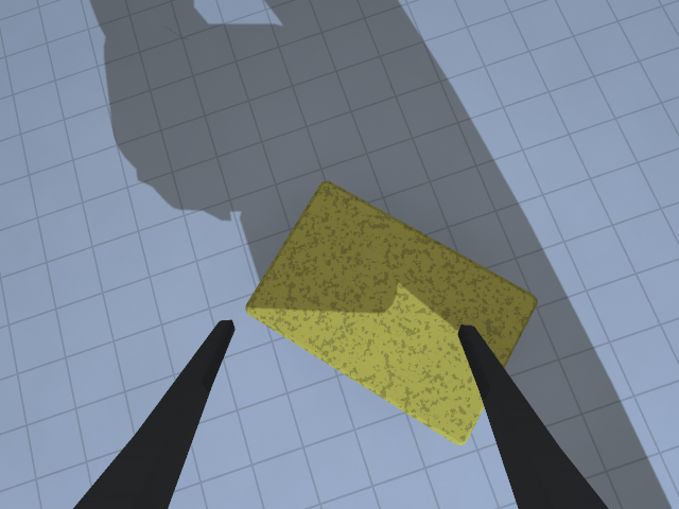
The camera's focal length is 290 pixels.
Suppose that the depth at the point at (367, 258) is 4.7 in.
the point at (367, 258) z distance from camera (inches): 4.7
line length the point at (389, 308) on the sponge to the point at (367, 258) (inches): 0.9
